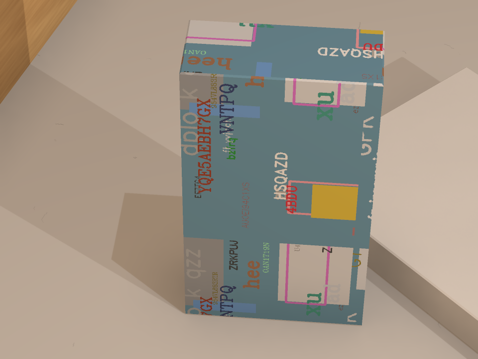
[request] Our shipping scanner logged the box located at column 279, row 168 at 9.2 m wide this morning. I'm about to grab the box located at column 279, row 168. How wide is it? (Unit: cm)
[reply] 9.2 m can't be right. It looks like about 9.2 cm.
